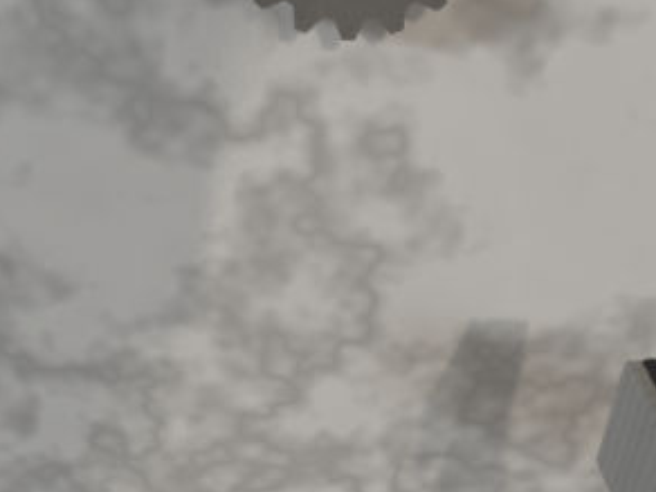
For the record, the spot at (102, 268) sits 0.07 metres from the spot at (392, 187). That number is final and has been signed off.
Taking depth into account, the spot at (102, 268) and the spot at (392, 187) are 0.07 metres apart.
